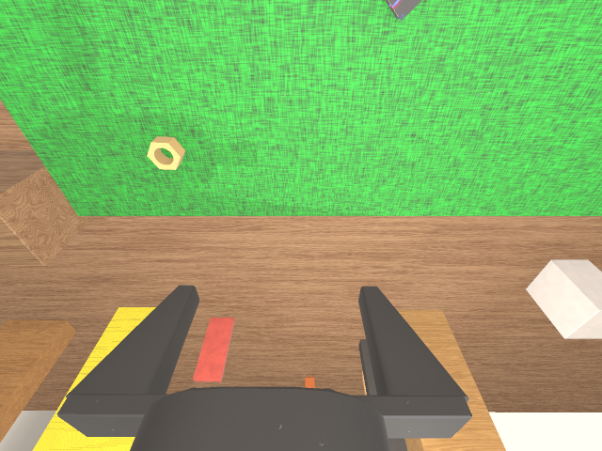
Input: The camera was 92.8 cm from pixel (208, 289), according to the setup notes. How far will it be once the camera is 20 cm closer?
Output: 72.8 cm
